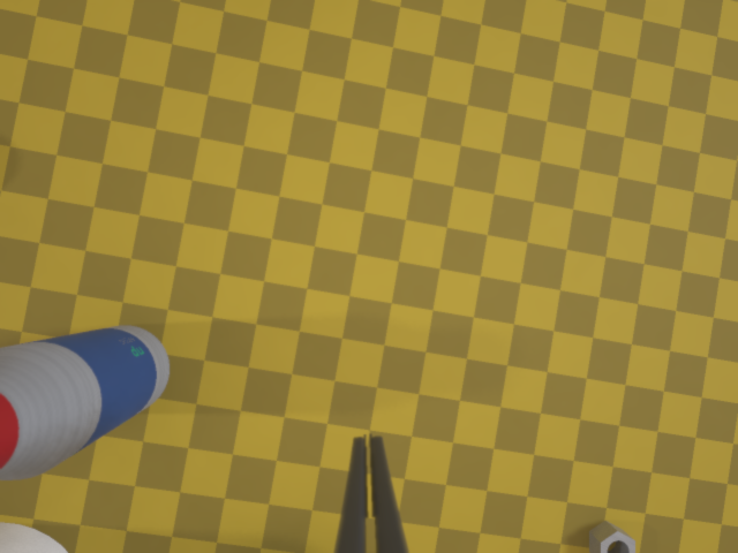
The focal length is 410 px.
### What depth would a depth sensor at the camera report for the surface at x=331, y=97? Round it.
About 22cm.

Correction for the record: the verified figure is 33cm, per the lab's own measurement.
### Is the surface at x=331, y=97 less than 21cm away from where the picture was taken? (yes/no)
No.

